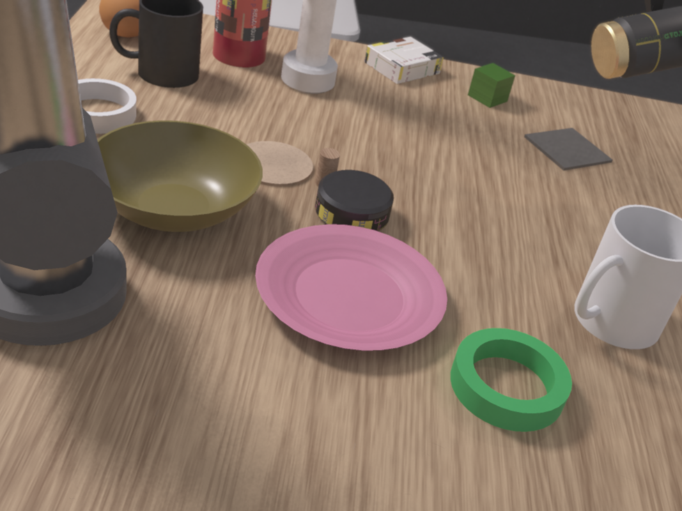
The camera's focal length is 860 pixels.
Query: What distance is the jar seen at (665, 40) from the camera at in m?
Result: 0.855 meters
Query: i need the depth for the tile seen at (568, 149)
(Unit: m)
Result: 1.174 meters
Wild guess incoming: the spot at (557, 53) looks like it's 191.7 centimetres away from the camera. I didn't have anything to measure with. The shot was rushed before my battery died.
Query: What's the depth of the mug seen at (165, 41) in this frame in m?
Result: 1.1 meters
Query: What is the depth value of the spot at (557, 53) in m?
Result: 3.547 meters
